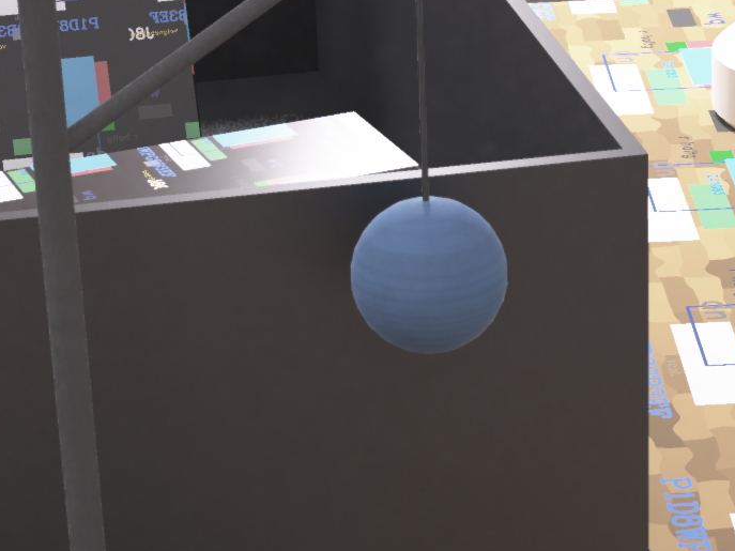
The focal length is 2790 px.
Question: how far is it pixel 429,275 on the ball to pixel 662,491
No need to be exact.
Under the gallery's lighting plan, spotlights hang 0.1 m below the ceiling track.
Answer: 0.26 m

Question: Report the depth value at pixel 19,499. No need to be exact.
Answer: 0.8 m

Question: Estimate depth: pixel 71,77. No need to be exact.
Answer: 1.17 m

